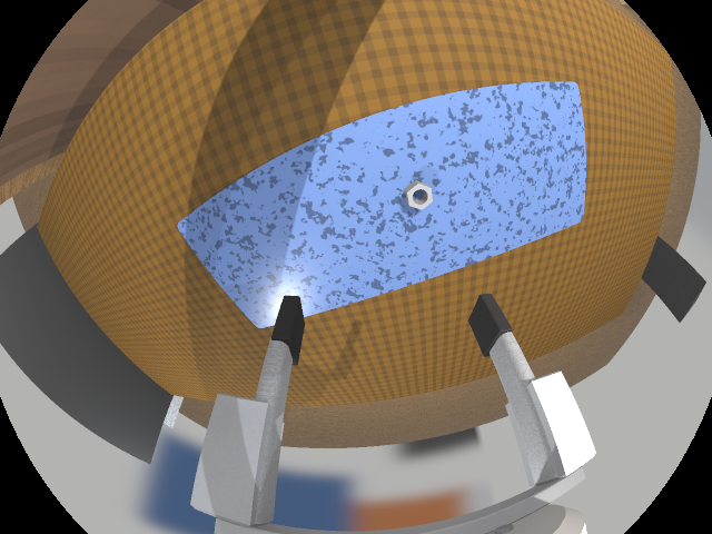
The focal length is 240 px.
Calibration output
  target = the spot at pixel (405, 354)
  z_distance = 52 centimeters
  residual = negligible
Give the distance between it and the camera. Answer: 52 centimeters.
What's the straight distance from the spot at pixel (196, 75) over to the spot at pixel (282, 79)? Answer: 13.3 centimeters.
